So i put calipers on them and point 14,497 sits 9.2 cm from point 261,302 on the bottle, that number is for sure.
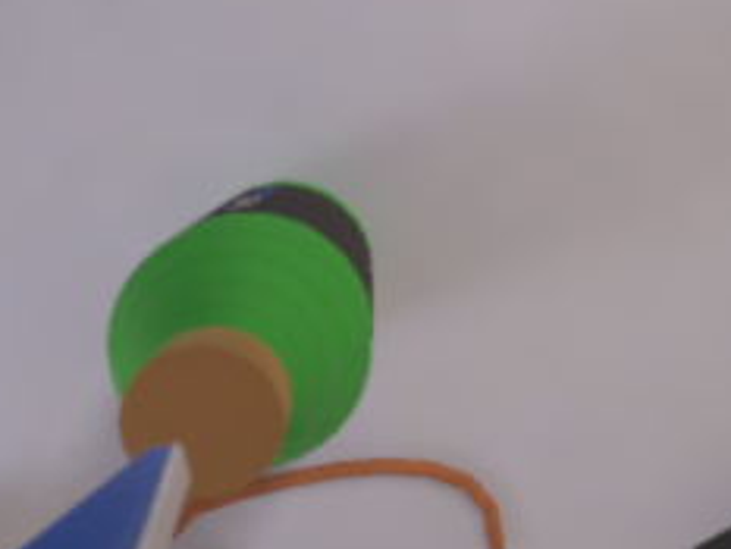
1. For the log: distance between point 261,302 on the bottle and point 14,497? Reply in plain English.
It comes to 9.2 cm.
